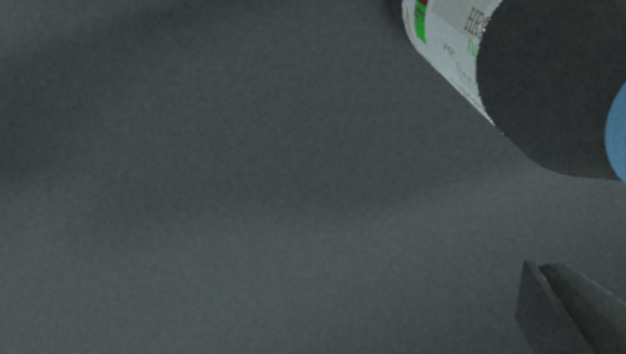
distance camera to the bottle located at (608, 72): 15.2 cm
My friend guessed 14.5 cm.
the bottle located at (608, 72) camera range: 15.2 cm
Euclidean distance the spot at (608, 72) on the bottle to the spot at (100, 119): 17.1 cm
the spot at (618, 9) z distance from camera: 15.8 cm
